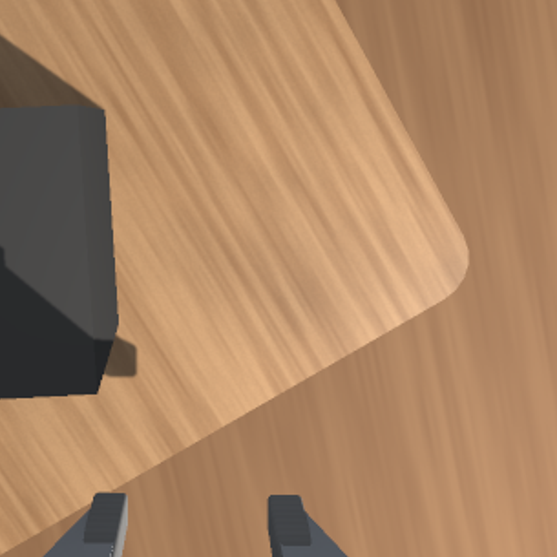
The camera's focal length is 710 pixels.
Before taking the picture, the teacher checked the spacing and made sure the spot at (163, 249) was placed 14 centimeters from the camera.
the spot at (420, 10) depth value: 13.7 centimeters
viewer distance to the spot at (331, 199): 14.3 centimeters
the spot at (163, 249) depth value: 14 centimeters
